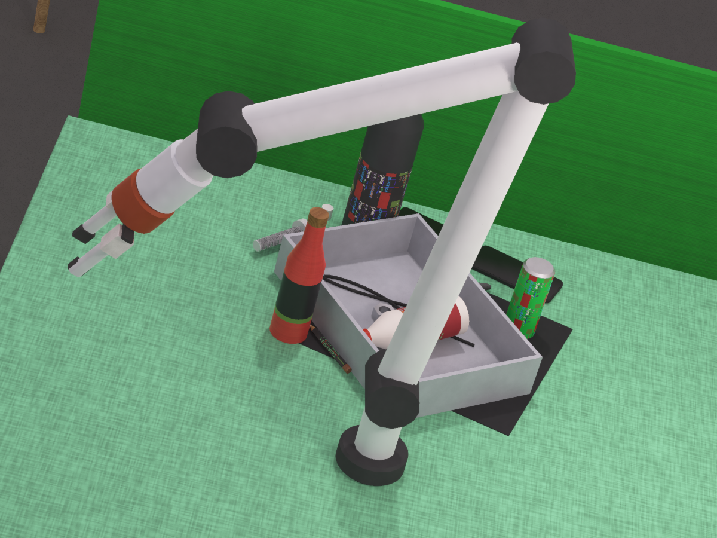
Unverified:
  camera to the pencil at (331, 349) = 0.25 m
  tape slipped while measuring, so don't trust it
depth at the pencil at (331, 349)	3.52 m.
